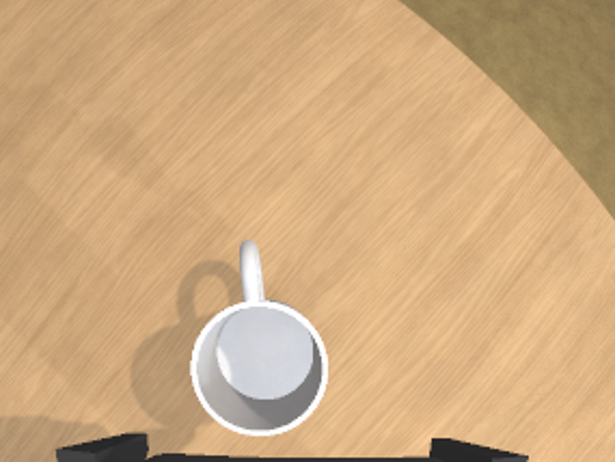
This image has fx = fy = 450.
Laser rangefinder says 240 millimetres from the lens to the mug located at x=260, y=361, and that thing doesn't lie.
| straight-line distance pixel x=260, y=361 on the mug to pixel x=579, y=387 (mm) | 210 |
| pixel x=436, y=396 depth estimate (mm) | 245 |
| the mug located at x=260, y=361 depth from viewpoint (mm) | 240 |
